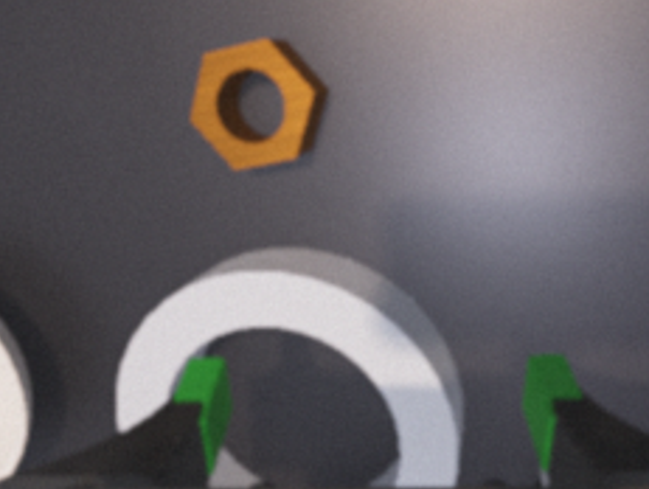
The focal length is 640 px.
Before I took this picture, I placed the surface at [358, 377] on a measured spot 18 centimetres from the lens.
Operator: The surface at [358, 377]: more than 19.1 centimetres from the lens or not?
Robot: no
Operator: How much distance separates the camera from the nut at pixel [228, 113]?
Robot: 16.1 centimetres
